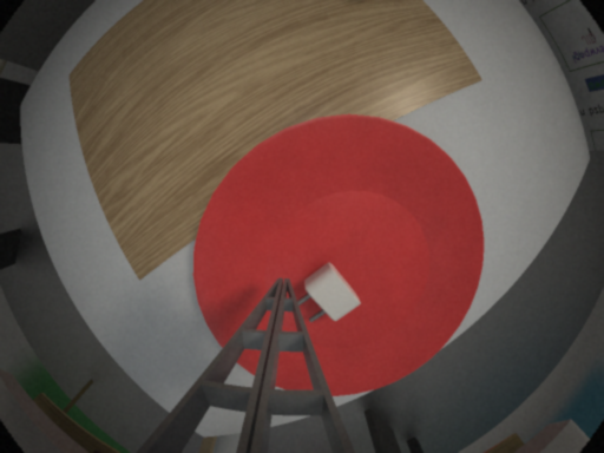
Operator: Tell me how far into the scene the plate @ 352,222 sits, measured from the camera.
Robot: Approx. 16.7 cm
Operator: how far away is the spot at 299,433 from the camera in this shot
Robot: Approx. 107.8 cm
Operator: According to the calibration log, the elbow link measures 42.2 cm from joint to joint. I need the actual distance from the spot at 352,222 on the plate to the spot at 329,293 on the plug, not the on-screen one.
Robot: Approx. 5.6 cm
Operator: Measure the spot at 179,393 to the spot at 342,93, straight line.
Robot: Approx. 38.9 cm
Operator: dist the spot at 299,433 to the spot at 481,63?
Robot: Approx. 189.4 cm
